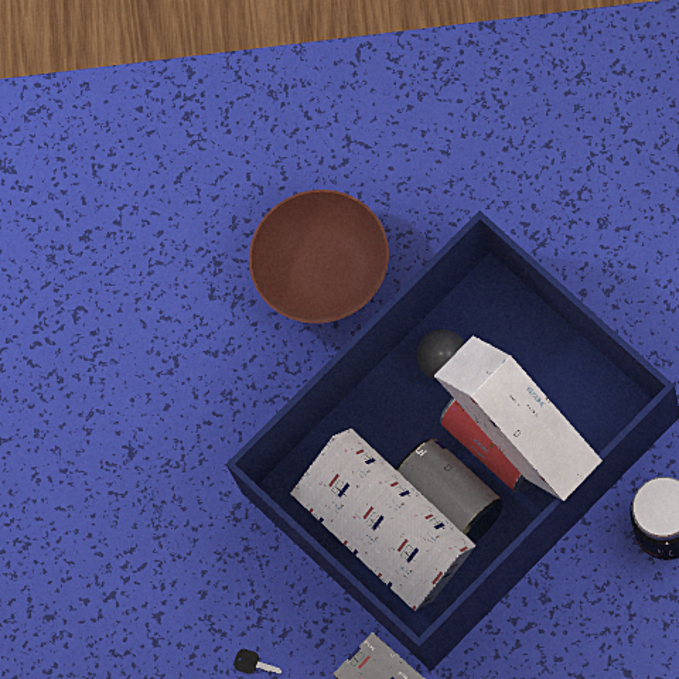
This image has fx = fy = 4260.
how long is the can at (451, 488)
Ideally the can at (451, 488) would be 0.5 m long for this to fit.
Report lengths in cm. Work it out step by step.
Distance ≈ 470.7 cm
Edge pixels: (412, 450), (492, 525)
Span in pixels = sqrt((492 - 412)^2 + (525 - 450)^2) = 110 px
True span = distance * span in pixels / focal length = 470.7 * 110 / 4260 = 12.2 cm
